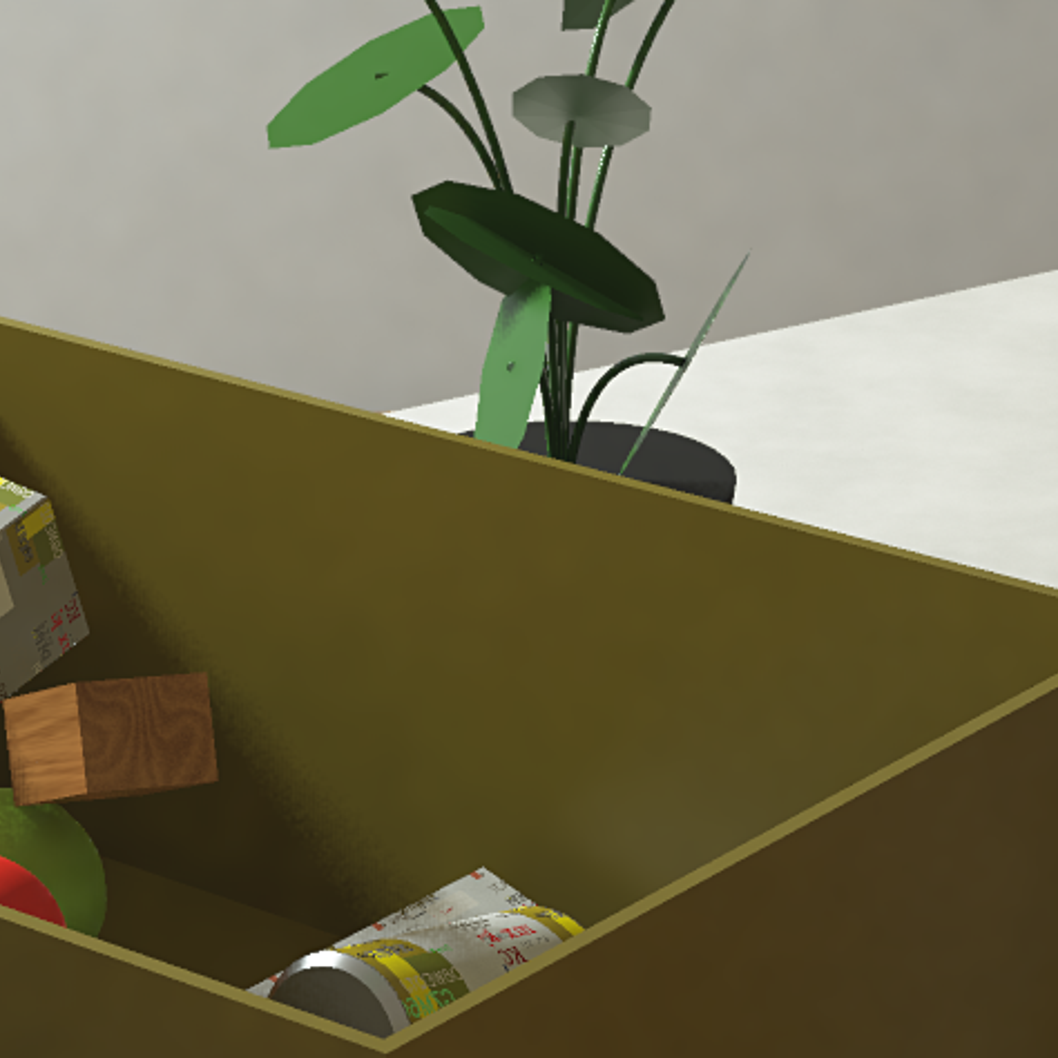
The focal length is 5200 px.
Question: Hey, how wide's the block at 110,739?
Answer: 0.04 m

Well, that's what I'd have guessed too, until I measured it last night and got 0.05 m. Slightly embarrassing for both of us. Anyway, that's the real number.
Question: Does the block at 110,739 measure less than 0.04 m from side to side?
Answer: No

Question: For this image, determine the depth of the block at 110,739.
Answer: 2.29 m

